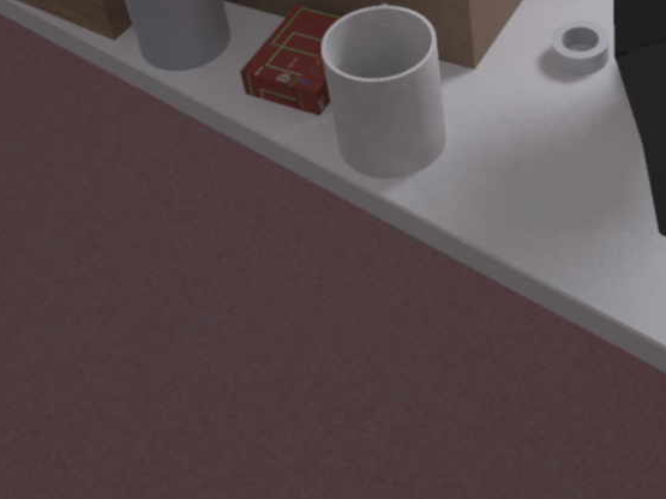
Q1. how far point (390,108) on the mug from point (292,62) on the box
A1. Around 151 millimeters, point to point.

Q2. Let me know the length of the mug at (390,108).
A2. I'd say 135 millimeters.

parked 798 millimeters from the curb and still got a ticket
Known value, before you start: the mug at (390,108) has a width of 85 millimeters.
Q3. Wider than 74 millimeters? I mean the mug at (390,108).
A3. Yes

